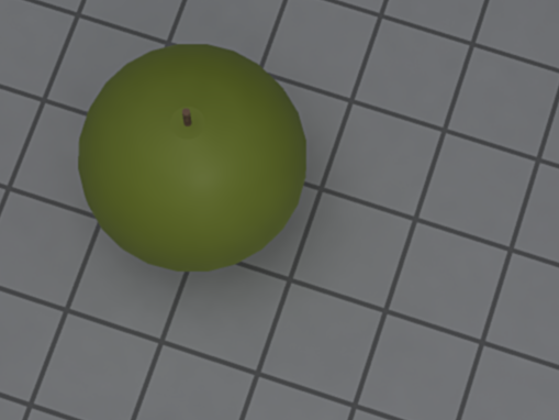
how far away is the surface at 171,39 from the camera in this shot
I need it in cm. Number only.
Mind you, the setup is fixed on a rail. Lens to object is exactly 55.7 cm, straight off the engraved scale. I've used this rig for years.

55.7

